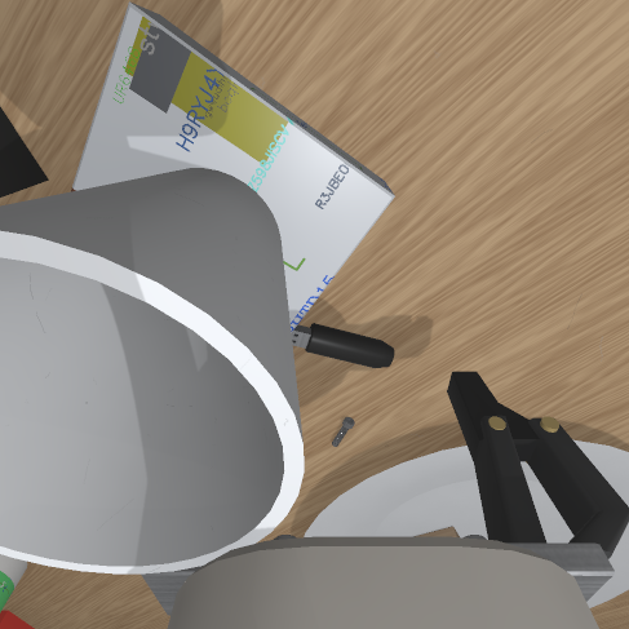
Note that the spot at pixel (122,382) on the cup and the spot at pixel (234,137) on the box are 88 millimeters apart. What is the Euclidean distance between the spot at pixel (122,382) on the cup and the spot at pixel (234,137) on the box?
88 millimeters.

